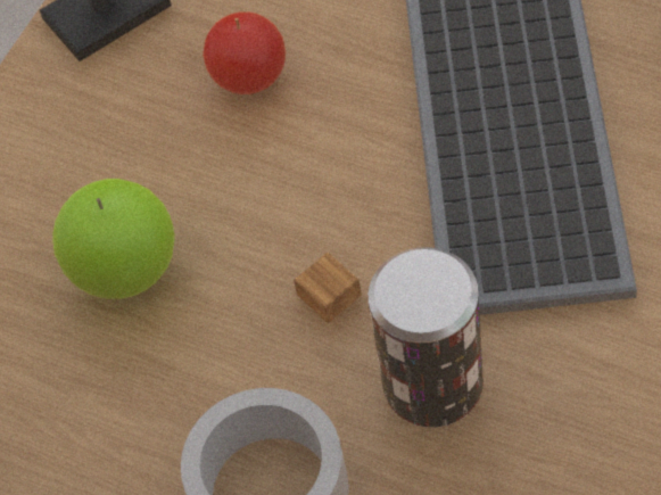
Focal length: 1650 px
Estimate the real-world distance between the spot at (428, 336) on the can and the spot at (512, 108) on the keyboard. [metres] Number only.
0.27
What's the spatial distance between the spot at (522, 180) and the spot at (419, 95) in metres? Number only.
0.107
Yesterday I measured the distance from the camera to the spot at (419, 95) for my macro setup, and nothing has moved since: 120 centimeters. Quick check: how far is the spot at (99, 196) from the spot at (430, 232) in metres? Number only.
0.23
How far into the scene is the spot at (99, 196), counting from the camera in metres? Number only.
1.105
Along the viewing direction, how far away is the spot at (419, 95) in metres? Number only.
1.2
